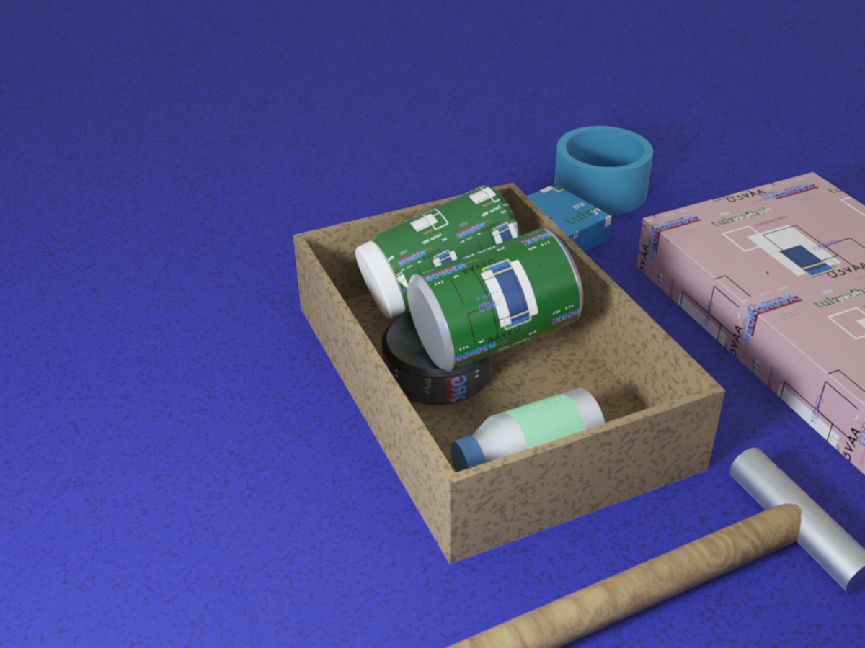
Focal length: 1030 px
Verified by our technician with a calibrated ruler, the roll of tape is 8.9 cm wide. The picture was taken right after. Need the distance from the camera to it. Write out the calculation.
Actual size = 8.9 cm (your figure)
Edge pixels: (556, 163), (649, 176)
Size in pixels = sqrt((649 - 556)**2 + (176 - 163)**2) = 94 px
Depth = focal length * actual size / size in pixels = 1030 * 8.9 / 94 = 97.5 cm
